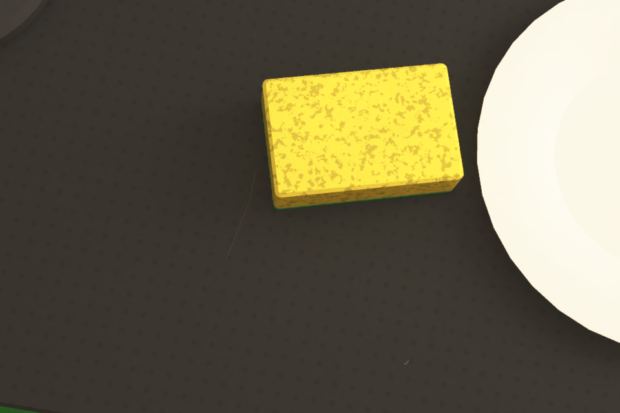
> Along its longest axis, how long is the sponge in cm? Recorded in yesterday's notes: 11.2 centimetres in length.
11.2 centimeters.
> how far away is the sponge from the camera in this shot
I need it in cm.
The depth is 61.9 centimeters.
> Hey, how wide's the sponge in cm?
7.8 centimeters
